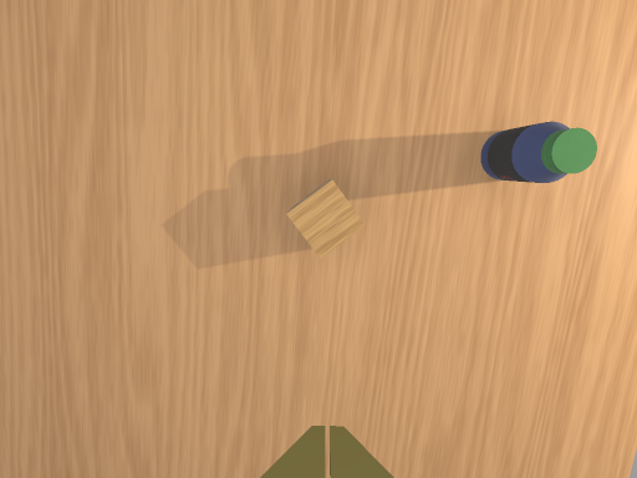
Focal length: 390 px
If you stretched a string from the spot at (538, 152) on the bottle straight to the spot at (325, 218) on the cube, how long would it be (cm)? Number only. 16.2
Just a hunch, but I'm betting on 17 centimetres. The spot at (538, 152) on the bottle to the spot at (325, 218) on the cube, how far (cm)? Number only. 16.2
